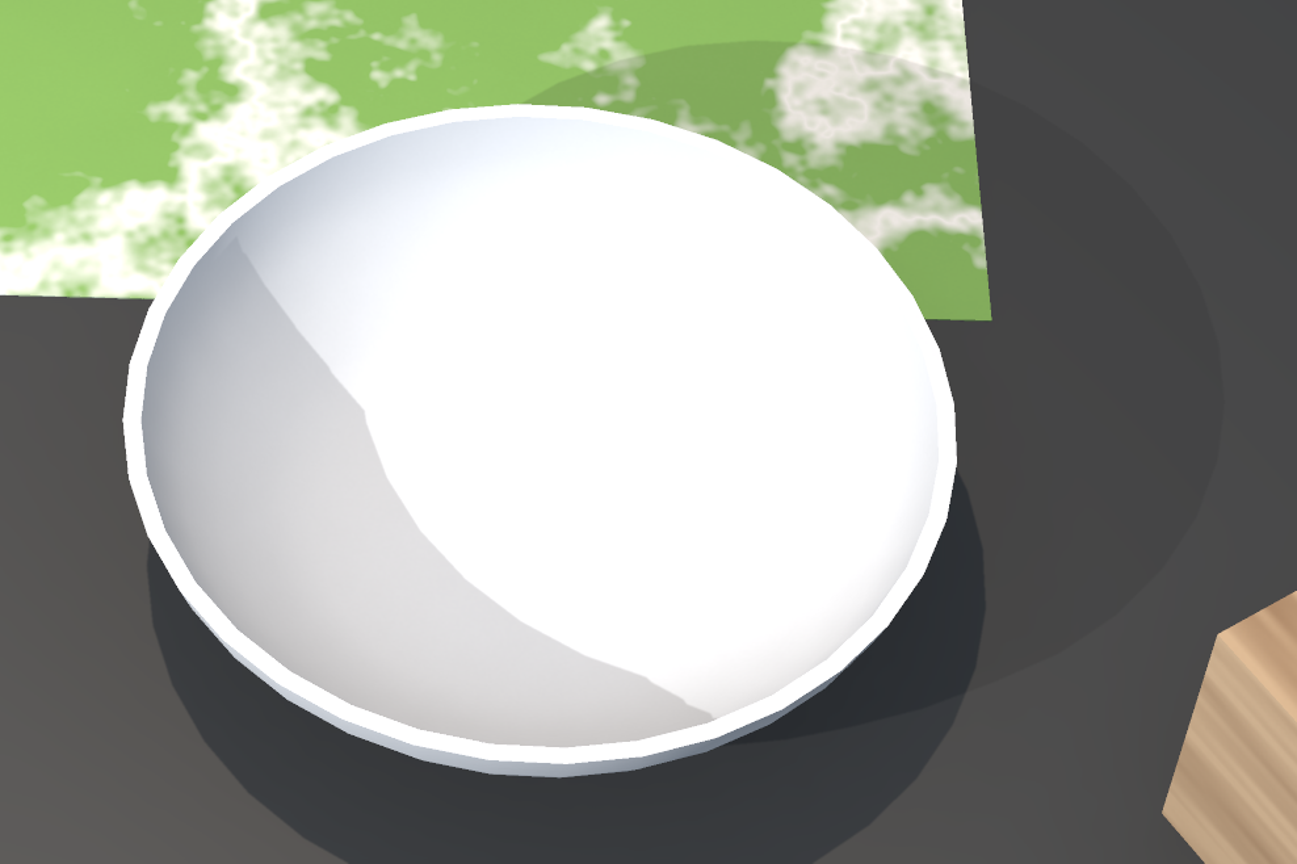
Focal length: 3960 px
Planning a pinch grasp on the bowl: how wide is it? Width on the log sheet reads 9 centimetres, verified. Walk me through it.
Actual size = 9.0 cm (from the question)
No estimate is needed, so the answer is 9.0 cm.
